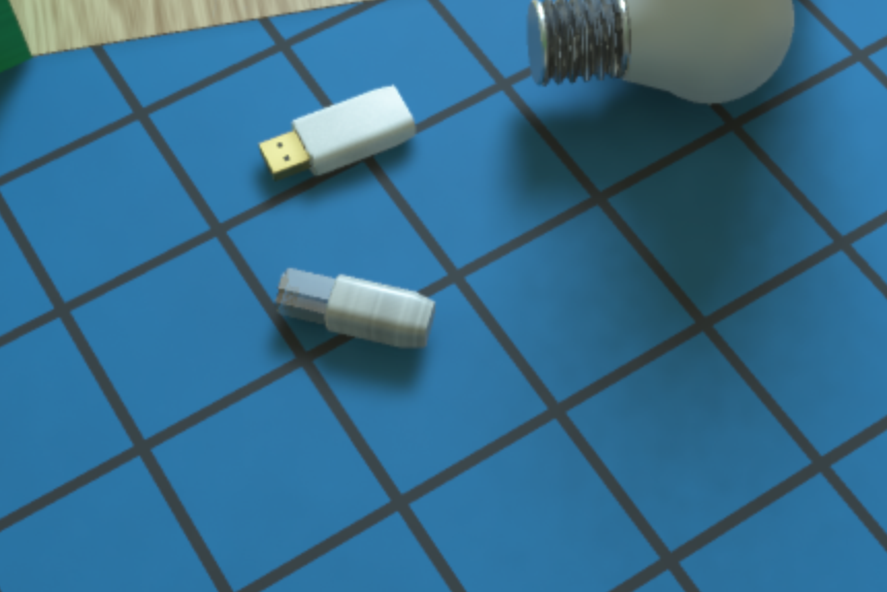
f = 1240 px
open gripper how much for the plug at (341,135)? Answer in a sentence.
The span of the plug at (341,135) from edge to edge is 0.7 inches.
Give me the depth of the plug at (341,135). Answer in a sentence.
The range from the camera to the plug at (341,135) is 14.6 inches.
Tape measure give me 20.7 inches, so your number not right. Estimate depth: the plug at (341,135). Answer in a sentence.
The z-distance from the camera to the plug at (341,135) is 20.7 inches.
